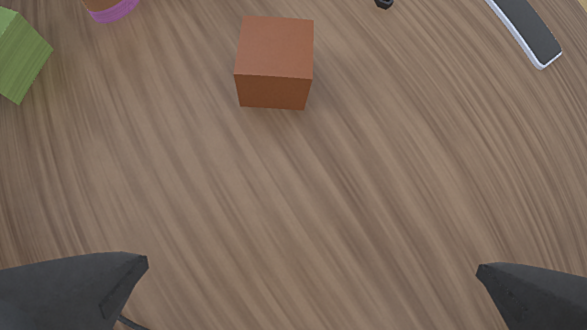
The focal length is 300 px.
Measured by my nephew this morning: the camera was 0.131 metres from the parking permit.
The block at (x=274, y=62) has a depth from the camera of 0.139 metres.
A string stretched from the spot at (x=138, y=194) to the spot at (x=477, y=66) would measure 0.259 metres.
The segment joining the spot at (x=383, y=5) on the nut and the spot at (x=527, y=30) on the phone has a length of 0.165 metres.
